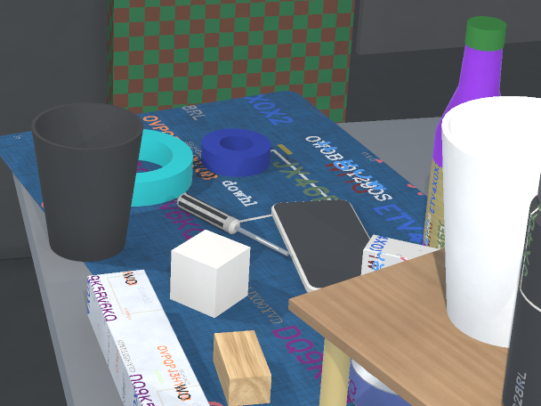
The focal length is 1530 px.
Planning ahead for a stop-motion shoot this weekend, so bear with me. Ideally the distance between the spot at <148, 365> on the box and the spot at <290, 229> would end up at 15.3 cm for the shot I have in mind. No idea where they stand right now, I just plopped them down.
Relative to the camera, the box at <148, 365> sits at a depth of 108.2 cm.
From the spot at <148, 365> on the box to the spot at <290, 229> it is 28.3 cm.
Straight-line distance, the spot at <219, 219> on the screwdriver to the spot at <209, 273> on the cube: 14.1 cm.
